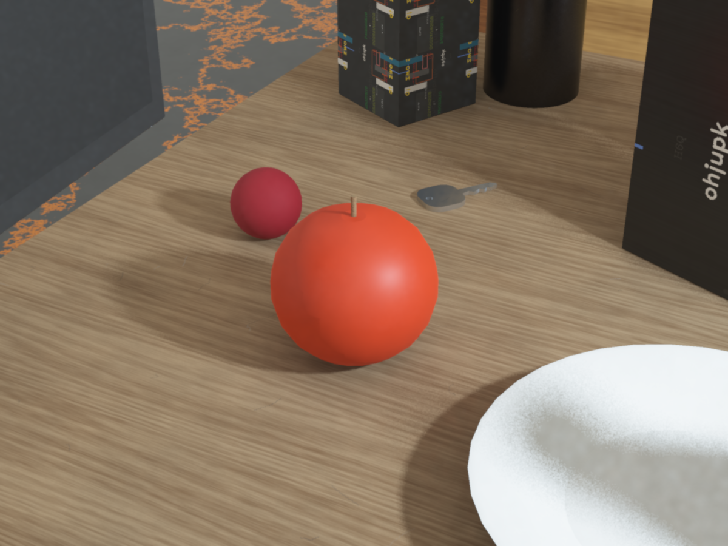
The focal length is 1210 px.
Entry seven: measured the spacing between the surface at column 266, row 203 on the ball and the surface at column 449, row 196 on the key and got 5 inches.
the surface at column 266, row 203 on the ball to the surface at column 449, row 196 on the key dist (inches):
5
